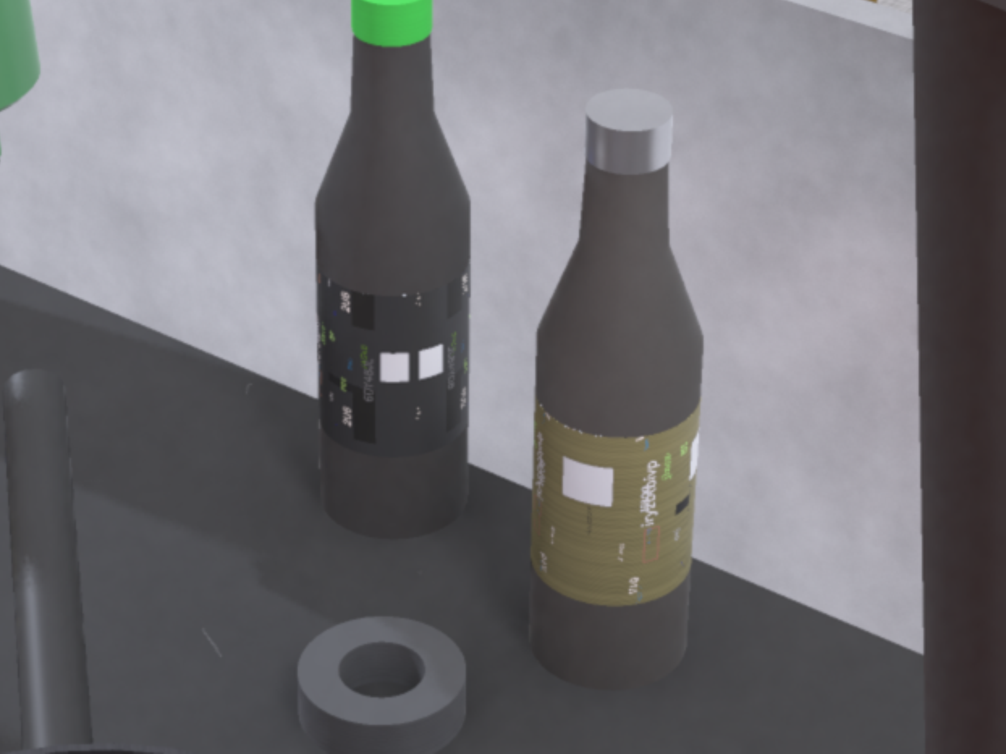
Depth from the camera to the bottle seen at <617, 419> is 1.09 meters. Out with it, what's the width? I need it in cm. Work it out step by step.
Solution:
Depth ≈ 109.0 cm, as given
Endpoints: (536, 387), (699, 392)
Span in pixels = √((699 − 536)² + (392 − 387)²) = 163 px
Focal length ≈ 3080 px
Real span = depth × span in pixels ÷ focal length = 109.0 × 163 ÷ 3080 = 5.8 cm
